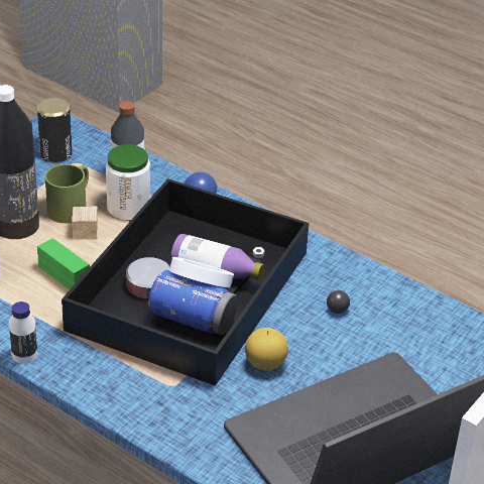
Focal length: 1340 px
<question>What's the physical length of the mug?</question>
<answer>0.4 ft</answer>
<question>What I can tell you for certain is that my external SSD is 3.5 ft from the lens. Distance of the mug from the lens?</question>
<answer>8.4 ft</answer>
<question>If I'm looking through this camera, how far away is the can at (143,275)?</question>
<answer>8 ft</answer>
